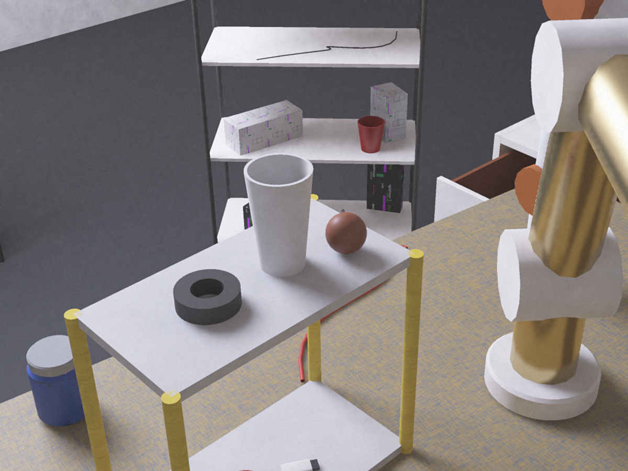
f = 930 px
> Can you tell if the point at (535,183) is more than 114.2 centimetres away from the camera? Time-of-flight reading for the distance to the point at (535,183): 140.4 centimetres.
yes
